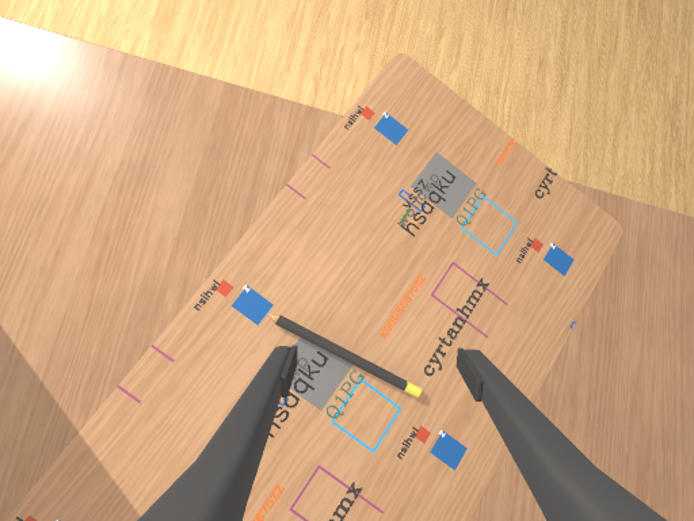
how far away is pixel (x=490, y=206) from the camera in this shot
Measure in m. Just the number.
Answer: 0.303
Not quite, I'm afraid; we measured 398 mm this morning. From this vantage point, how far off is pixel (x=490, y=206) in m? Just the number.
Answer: 0.398
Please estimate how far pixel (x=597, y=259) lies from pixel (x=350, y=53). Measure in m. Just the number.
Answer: 1.33
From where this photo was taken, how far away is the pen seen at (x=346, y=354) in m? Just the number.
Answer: 0.338
